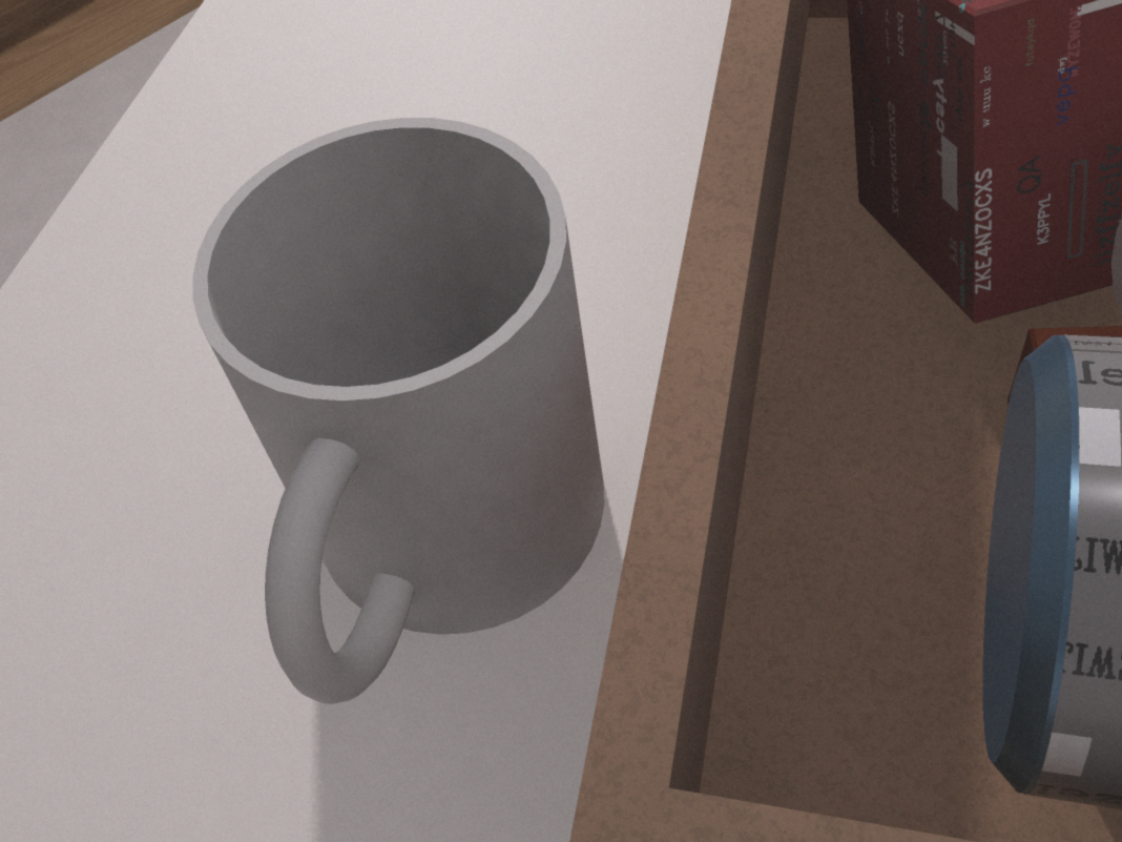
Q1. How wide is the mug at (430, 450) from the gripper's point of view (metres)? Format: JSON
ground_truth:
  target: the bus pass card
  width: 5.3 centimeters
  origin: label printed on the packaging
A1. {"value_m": 0.067}

